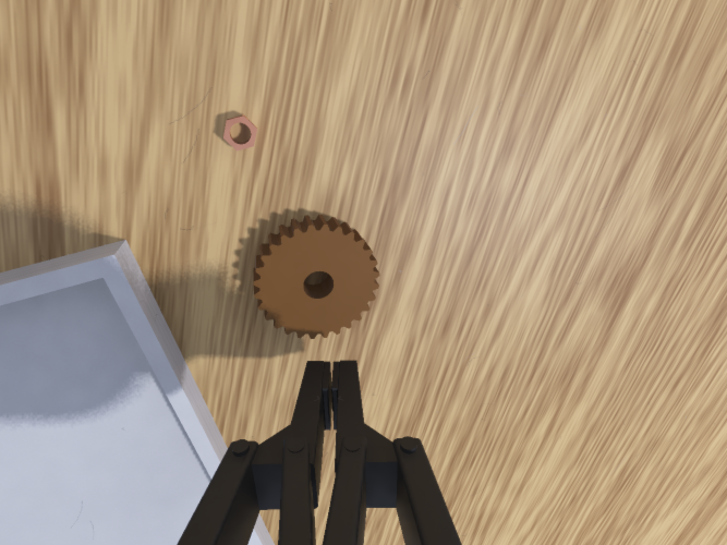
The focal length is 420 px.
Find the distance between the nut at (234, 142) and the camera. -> around 133 millimeters
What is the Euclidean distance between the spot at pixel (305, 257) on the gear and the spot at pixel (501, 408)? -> around 141 millimeters
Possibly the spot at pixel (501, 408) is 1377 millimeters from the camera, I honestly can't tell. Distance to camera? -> around 222 millimeters
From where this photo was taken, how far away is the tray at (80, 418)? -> around 161 millimeters
